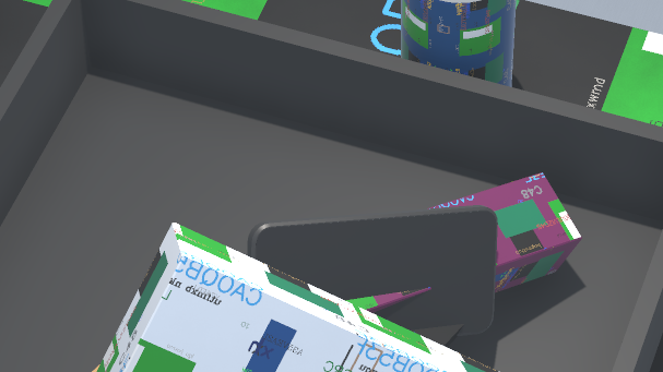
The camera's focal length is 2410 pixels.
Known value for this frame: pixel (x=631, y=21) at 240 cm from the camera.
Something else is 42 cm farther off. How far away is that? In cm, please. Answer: 282 cm
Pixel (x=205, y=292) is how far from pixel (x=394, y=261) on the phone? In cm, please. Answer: approximately 23.7 cm
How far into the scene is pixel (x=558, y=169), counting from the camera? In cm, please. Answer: approximately 144.6 cm
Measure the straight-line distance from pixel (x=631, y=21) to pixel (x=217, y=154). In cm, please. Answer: approximately 99.4 cm
